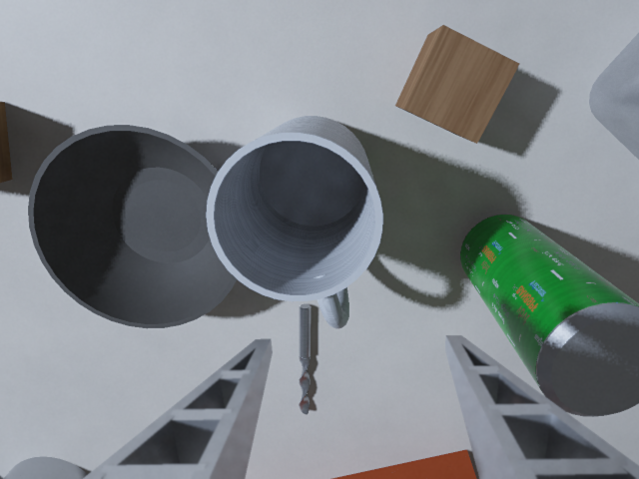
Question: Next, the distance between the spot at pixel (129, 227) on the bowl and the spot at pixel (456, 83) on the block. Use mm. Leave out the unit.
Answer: 220

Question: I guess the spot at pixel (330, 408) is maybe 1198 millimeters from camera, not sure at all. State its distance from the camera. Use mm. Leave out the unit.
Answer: 343

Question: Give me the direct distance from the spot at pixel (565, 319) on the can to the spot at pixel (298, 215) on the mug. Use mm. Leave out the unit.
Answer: 171

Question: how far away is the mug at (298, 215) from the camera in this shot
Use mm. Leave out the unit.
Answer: 289

